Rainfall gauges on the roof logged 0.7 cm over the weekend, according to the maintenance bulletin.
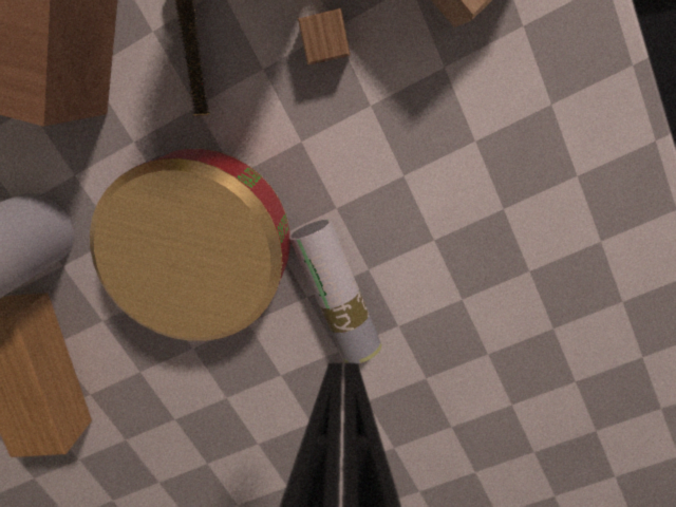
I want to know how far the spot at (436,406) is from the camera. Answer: 28 cm.
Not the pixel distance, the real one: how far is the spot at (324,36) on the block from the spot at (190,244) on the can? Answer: It's about 10.1 cm.
